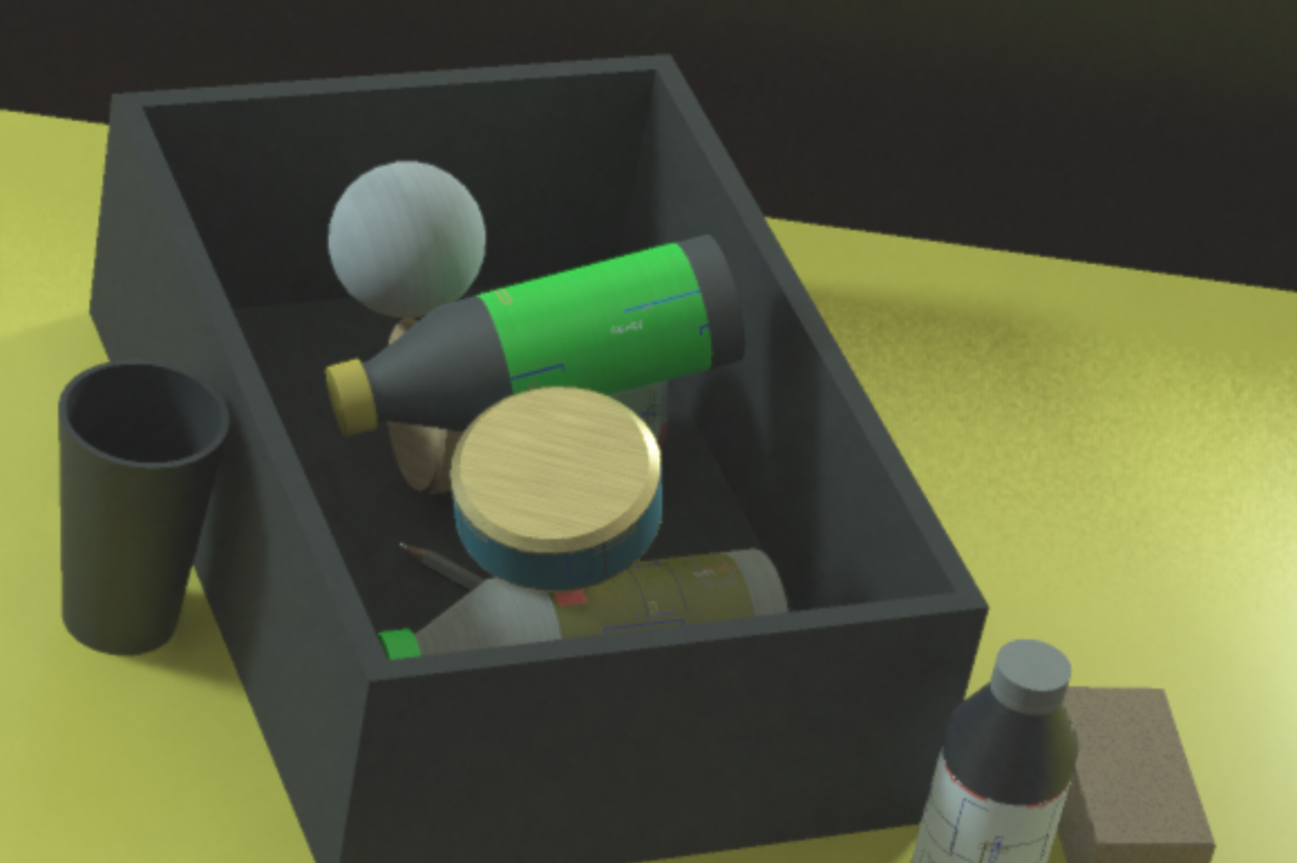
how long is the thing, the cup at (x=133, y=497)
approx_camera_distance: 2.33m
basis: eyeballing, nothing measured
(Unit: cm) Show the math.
Depth ≈ 197.5 cm
Edges: (144, 361), (144, 651)
Size in the image = 651 − 361 = 290 px
Focal length ≈ 4820 px
Physical size = depth × size in the image ÷ focal length = 197.5 × 290 ÷ 4820 = 11.9 cm
